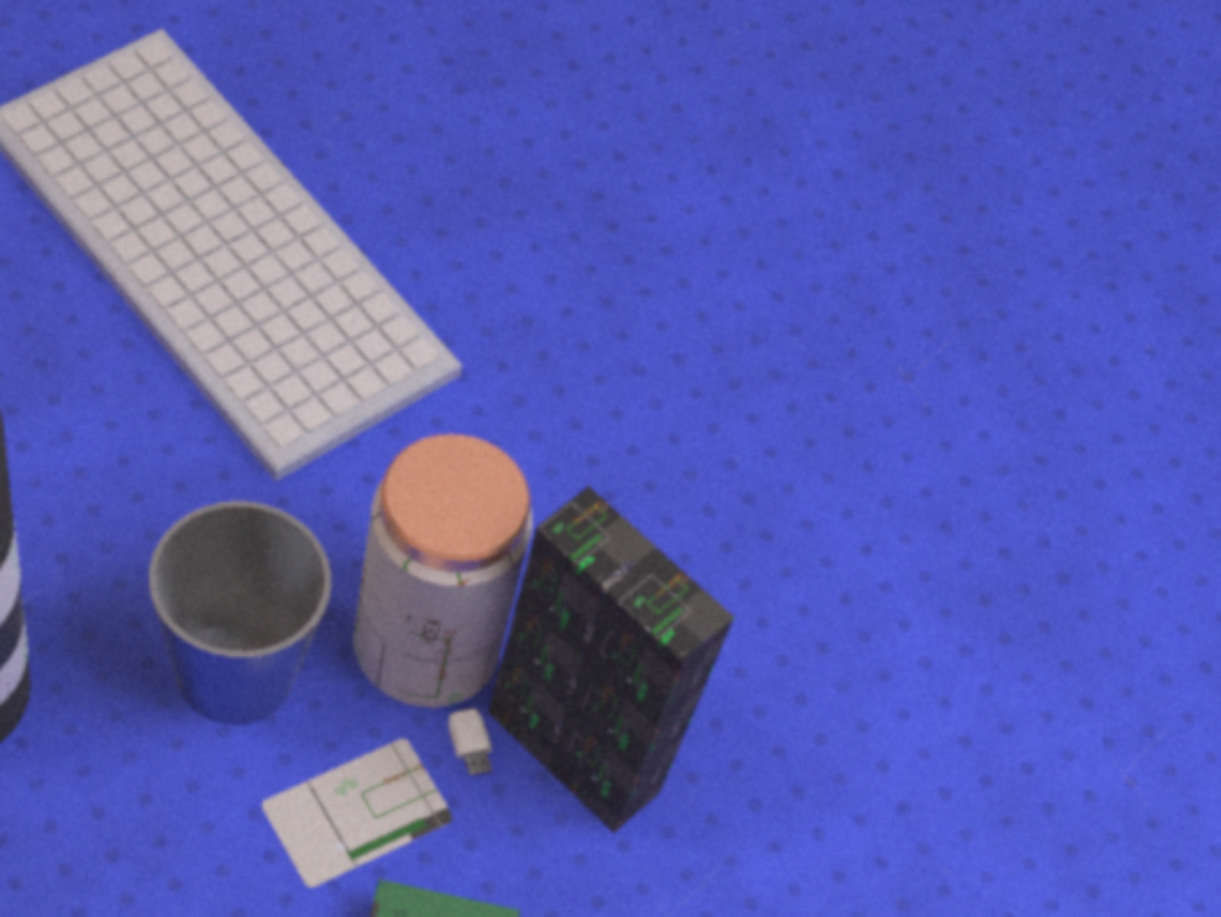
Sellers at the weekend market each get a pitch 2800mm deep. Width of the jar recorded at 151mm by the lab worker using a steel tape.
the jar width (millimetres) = 151
